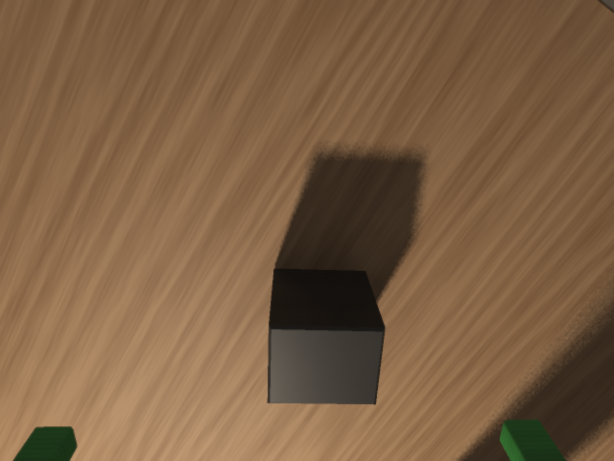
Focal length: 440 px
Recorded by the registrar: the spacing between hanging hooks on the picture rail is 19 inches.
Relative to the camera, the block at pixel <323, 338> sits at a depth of 7.6 inches.
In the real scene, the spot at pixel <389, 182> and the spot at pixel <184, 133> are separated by 4.2 inches, point to point.
